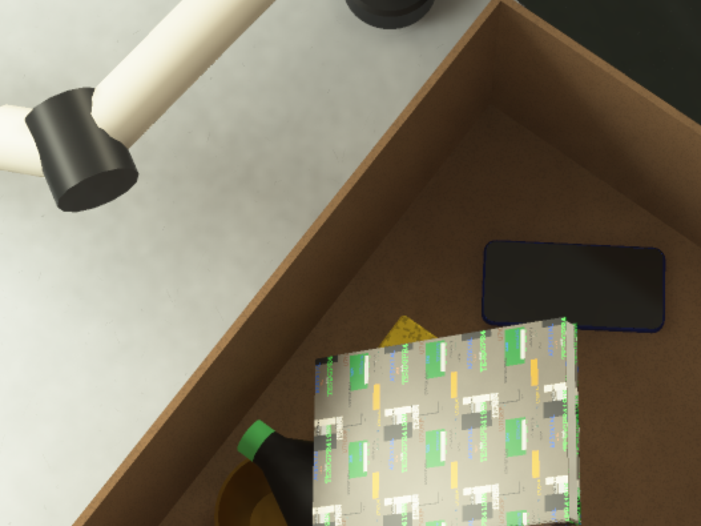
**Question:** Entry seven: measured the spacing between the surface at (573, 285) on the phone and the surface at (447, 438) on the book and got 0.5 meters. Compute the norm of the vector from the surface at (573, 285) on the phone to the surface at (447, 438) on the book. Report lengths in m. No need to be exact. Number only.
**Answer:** 0.5

